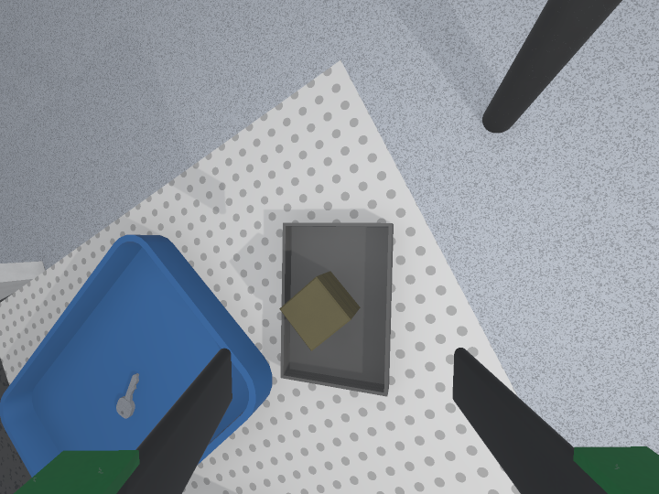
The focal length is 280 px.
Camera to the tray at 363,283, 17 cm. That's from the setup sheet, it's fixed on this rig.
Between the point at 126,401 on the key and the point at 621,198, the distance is 87.3 cm.
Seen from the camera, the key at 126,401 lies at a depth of 22.3 cm.
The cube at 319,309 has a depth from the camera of 14.8 cm.
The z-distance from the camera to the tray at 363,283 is 17 cm.
